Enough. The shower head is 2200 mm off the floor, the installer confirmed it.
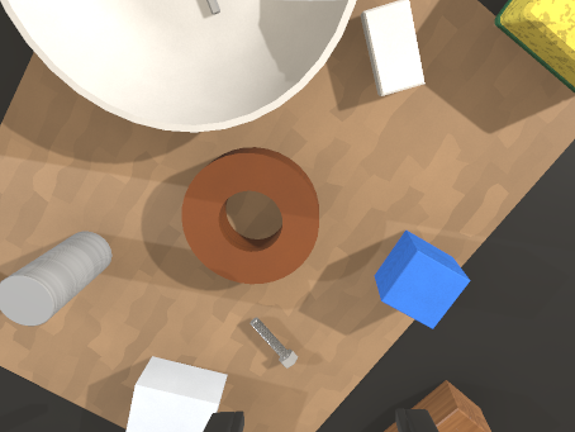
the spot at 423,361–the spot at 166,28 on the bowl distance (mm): 230
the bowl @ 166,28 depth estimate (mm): 220
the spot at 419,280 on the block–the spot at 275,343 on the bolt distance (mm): 96
